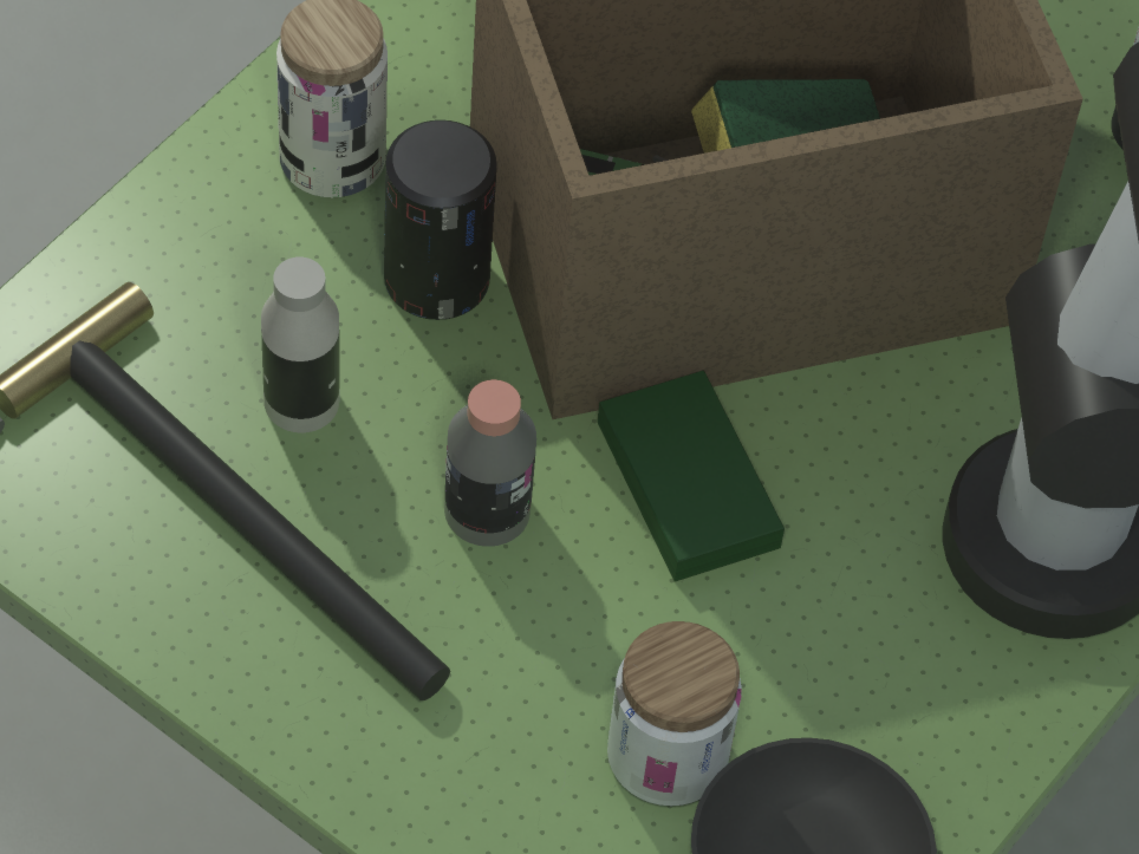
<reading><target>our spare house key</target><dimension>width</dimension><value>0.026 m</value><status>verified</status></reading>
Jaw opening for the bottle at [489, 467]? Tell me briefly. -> Around 0.05 m across.
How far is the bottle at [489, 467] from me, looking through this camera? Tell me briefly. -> Estimated at 1.98 m.
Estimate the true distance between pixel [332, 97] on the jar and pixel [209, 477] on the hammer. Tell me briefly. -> I get 0.25 m.
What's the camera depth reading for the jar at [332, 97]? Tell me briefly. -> Looks like 2.1 m.
